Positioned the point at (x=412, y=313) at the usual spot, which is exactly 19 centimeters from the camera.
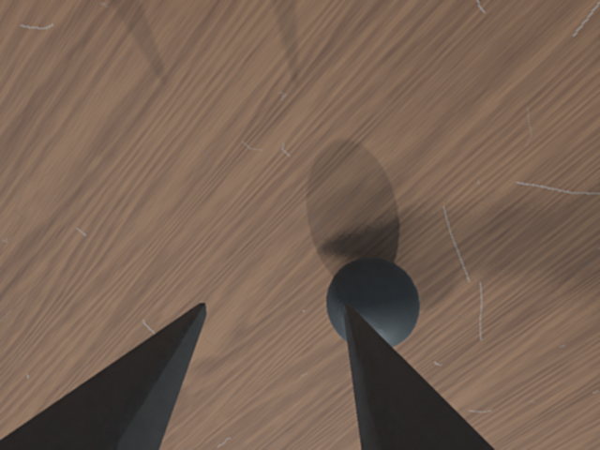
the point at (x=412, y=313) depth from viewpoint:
19 centimeters.
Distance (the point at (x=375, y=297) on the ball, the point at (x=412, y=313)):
2.3 centimeters.
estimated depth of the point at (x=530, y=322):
24.4 centimeters.
